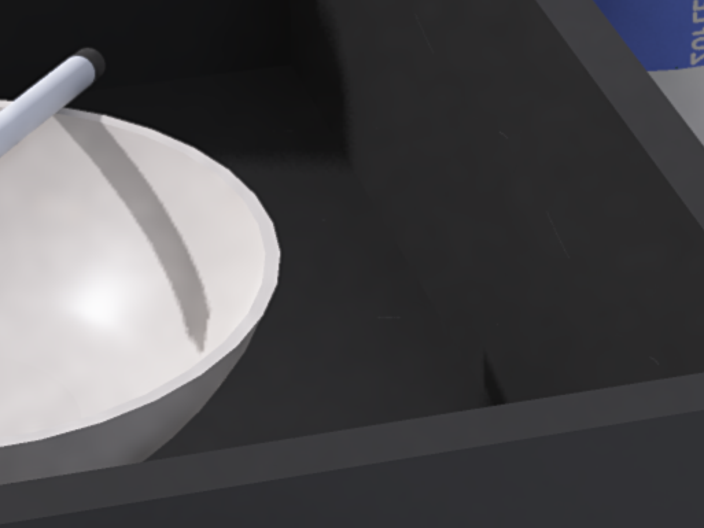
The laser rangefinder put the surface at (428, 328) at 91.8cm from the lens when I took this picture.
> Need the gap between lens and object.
91.8cm
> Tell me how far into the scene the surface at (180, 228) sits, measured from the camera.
81.7cm
